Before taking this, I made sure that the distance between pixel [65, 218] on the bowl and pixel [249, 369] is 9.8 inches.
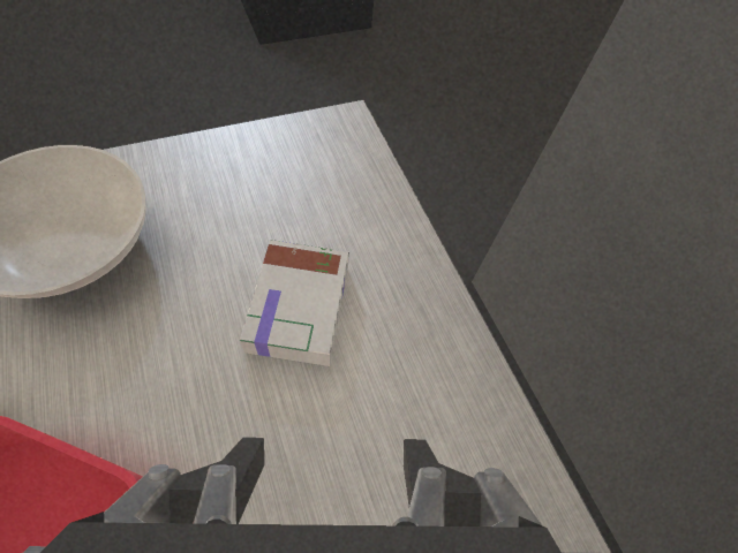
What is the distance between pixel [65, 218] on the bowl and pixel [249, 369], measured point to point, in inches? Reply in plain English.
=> From what you told me, 9.8 inches.
